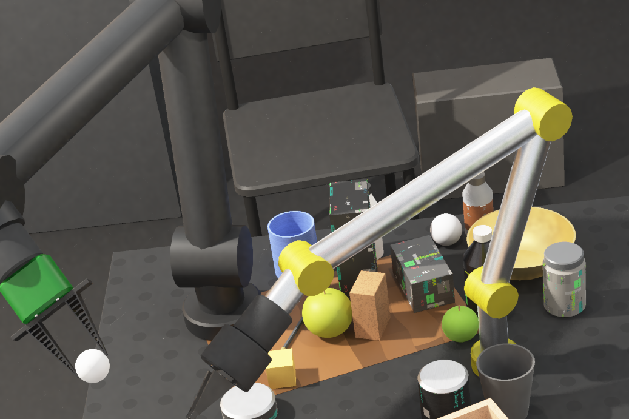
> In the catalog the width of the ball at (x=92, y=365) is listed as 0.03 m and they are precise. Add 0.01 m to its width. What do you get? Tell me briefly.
That would be 0.04 m.
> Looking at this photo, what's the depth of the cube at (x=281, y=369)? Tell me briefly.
The cube at (x=281, y=369) sits 1.54 m from the camera.
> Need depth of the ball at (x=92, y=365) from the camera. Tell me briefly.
The depth at the ball at (x=92, y=365) is 1.23 m.
